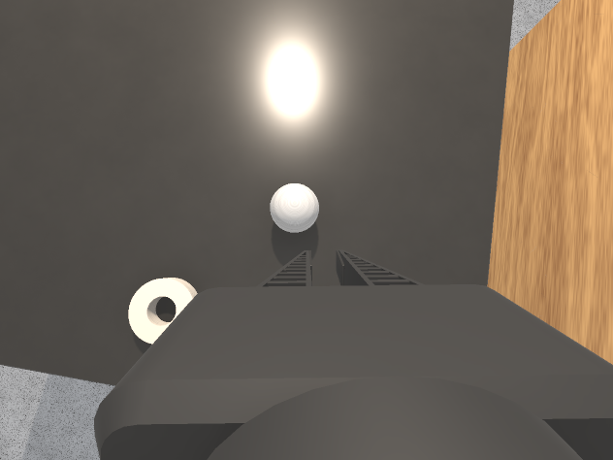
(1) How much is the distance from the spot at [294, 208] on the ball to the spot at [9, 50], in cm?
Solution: It comes to 43.9 centimeters.
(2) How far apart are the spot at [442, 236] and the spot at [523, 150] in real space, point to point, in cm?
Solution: ~51.7 centimeters
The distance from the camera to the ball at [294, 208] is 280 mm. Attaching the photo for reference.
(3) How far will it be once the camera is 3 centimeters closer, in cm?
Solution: That would be 25 centimeters.
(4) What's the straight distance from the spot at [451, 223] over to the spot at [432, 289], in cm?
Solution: I get 31.5 centimeters.
